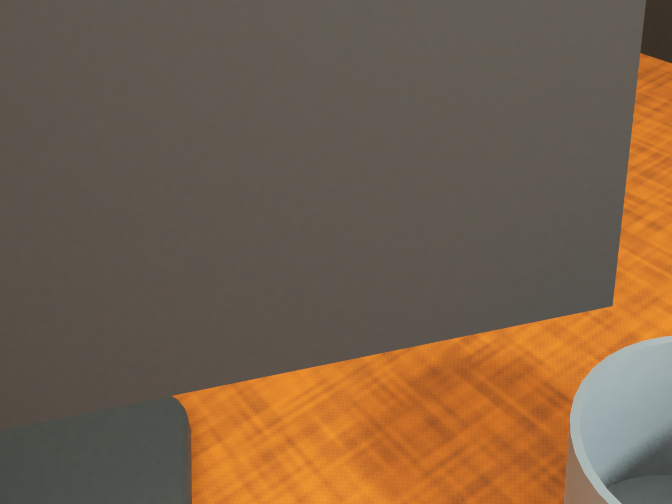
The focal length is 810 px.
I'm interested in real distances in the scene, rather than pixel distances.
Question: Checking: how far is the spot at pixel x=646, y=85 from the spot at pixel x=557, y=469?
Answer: 13.3 inches.

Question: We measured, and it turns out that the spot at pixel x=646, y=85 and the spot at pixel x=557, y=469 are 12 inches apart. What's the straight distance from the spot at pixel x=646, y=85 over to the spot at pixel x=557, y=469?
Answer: 12 inches.

